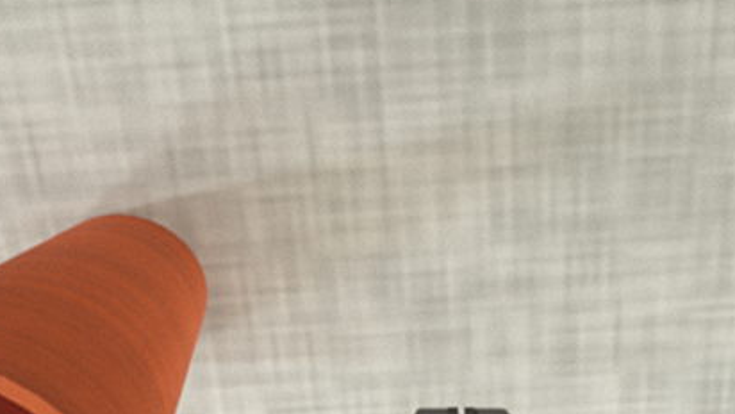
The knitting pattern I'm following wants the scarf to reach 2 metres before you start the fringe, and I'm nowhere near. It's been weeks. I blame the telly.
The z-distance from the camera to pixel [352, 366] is 0.211 metres.
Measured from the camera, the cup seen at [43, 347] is 0.122 metres away.
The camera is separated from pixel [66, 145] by 0.192 metres.
